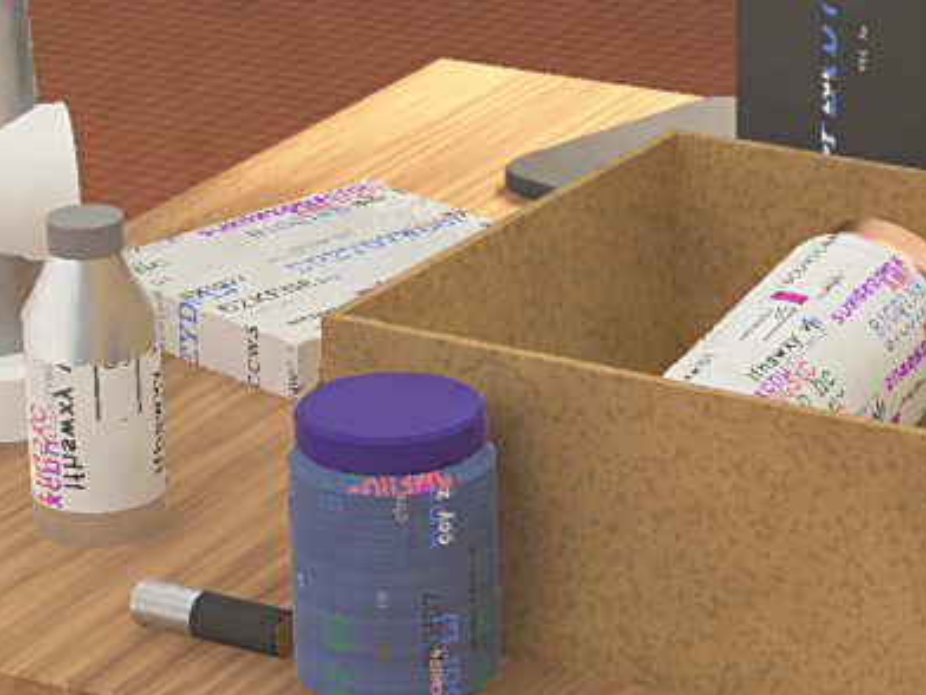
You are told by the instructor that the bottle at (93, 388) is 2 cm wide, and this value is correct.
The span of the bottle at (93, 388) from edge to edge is 2 cm.
